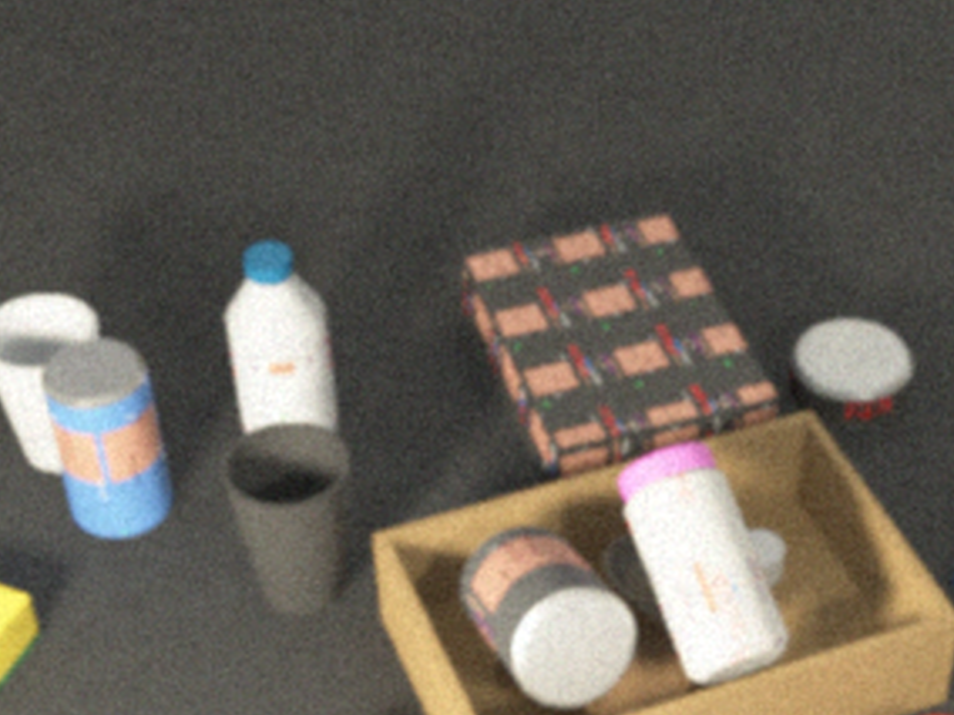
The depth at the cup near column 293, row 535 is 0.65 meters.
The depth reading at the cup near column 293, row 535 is 0.65 meters.
